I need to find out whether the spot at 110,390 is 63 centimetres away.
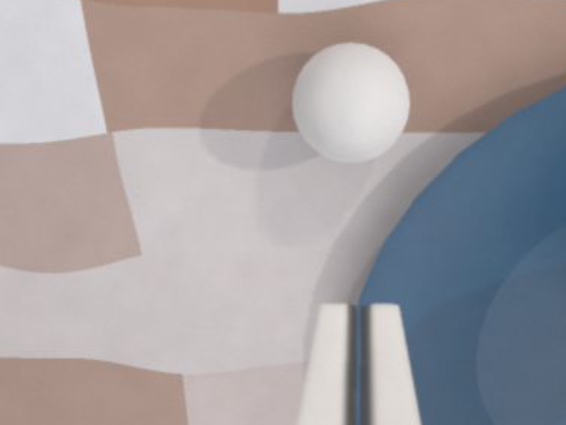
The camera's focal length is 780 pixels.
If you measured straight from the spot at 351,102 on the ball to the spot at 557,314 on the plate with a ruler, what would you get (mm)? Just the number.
137

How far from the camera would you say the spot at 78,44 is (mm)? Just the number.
285

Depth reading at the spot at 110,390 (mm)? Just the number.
346

